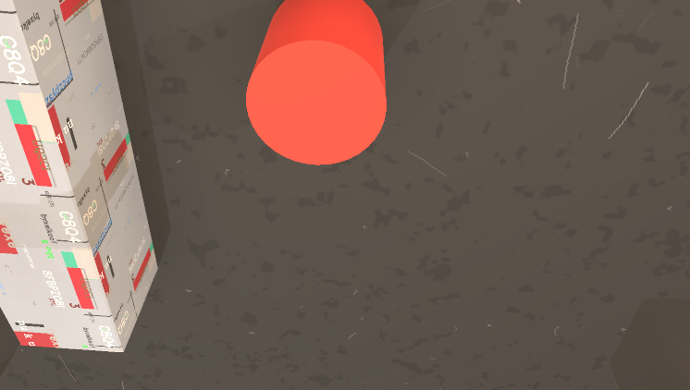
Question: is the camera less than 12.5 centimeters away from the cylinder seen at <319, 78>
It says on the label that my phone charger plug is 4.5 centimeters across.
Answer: No

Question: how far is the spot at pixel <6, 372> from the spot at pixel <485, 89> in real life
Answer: About 36.3 centimeters

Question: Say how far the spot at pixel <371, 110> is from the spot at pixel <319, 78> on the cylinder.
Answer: About 2 centimeters

